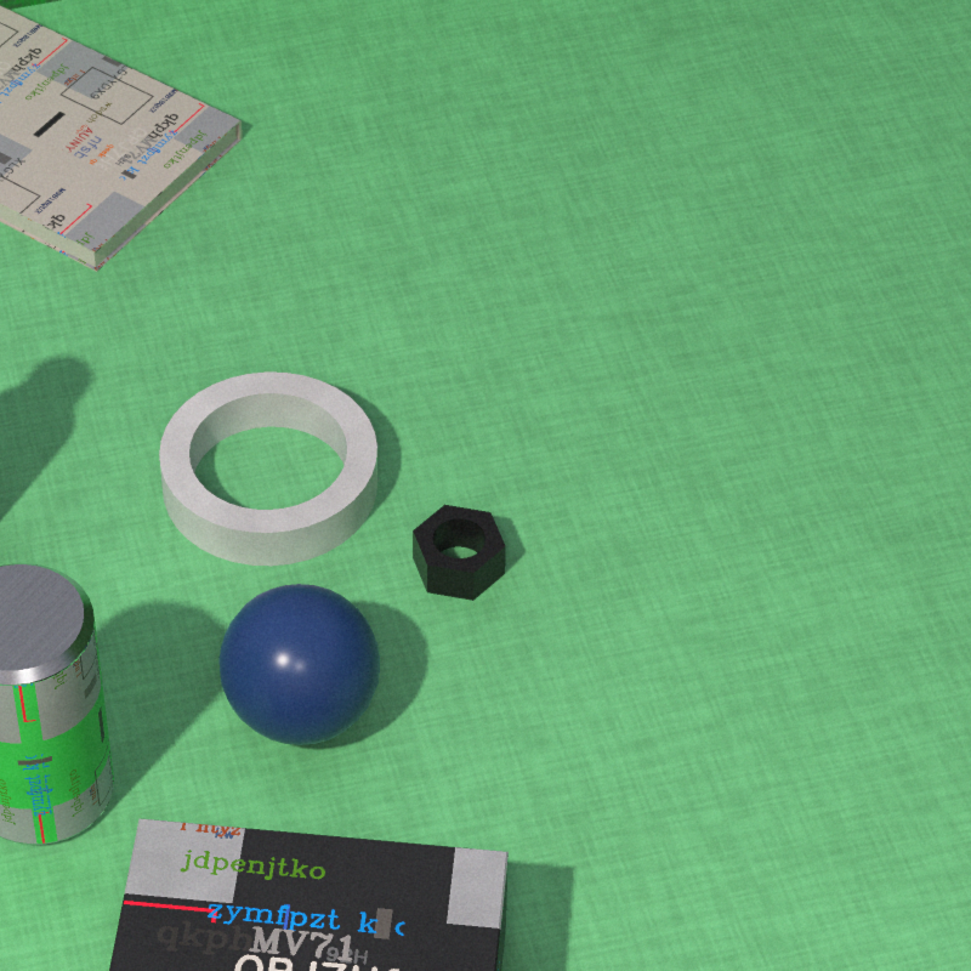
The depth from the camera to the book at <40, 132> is 1.7 m.
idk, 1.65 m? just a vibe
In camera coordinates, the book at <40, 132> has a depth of 1.7 m.
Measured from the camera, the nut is 1.5 m away.
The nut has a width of 0.04 m.
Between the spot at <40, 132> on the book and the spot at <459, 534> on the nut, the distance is 0.36 m.
